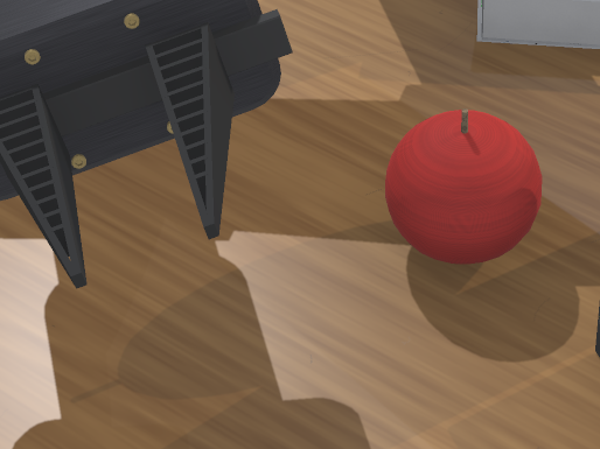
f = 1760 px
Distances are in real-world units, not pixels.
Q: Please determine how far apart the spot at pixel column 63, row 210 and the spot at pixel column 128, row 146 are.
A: 0.081 m
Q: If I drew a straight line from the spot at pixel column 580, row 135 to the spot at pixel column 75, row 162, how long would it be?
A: 0.245 m
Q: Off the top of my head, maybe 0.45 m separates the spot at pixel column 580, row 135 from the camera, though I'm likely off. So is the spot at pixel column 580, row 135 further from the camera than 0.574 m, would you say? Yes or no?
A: Yes
